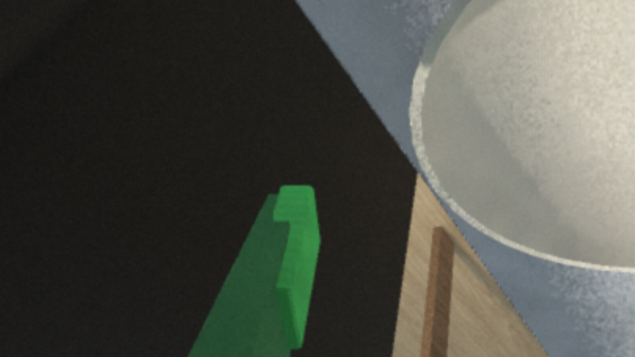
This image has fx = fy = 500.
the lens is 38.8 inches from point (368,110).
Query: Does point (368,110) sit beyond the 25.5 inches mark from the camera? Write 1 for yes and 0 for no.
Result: 1
